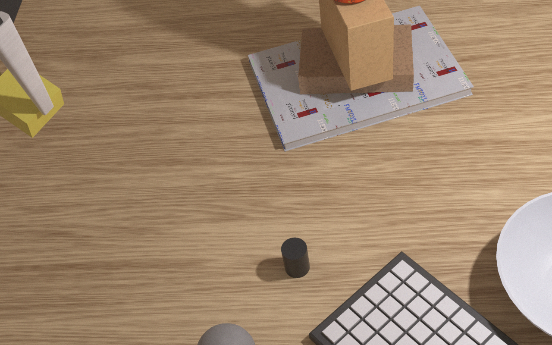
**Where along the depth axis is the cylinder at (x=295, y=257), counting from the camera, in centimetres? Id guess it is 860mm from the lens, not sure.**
74.3 centimeters

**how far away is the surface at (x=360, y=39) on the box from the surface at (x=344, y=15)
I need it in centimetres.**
3.1 centimeters

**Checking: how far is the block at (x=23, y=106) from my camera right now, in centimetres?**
68.4 centimeters

